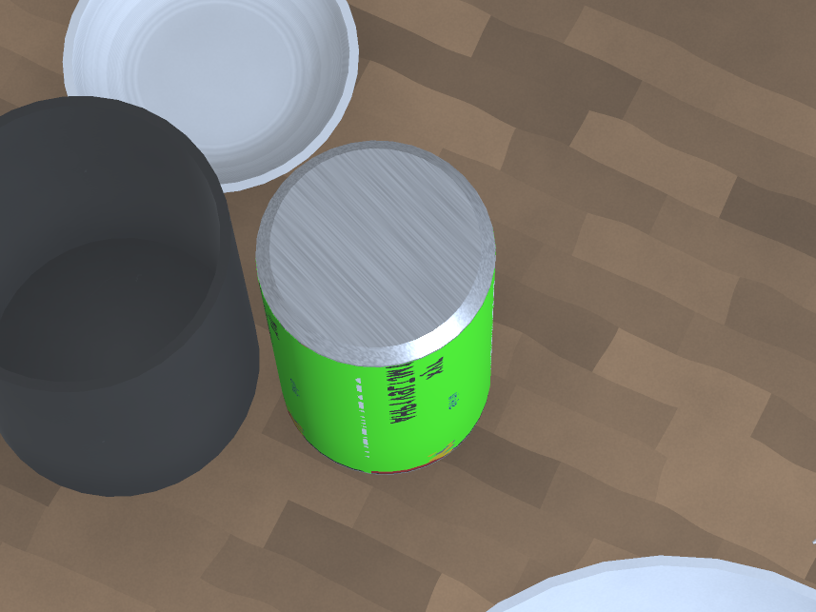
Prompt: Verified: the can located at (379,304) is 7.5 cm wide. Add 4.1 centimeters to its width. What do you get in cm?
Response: 11.6 centimeters

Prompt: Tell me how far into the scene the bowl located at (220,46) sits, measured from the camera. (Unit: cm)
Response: 101.9 centimeters

